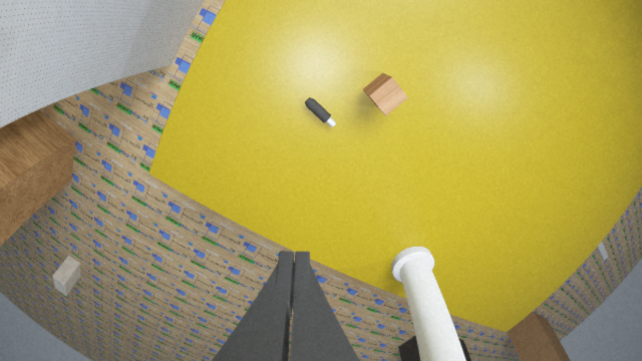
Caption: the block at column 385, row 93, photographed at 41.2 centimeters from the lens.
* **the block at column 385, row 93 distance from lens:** 41.2 centimeters
